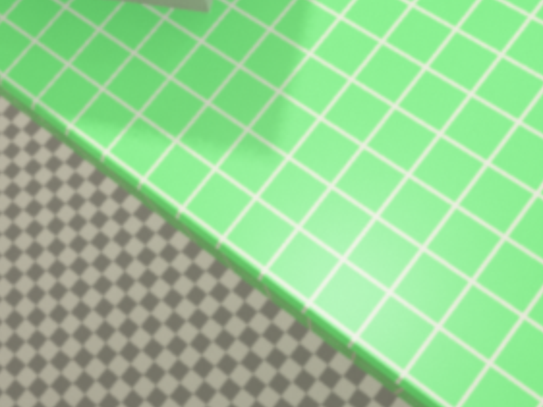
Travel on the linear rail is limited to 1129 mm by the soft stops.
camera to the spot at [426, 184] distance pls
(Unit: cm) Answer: Approx. 21.7 cm
